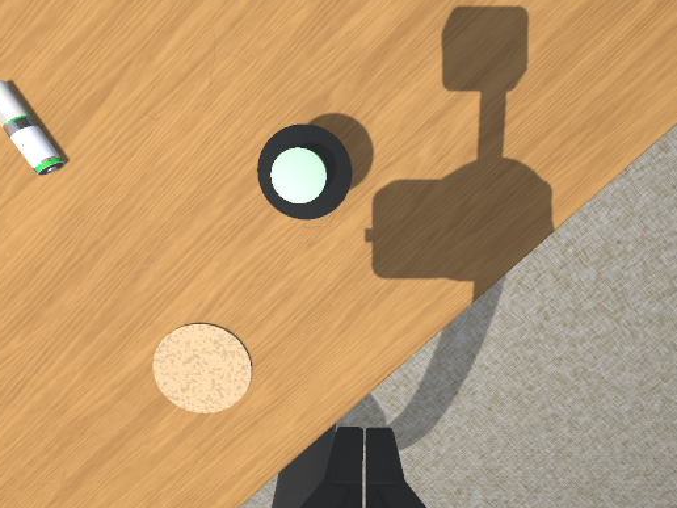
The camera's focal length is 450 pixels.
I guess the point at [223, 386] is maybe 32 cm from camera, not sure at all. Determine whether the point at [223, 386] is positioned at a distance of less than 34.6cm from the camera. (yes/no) no
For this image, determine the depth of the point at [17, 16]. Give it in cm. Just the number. 35.5
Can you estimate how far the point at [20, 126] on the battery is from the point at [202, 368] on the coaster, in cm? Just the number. 23.9
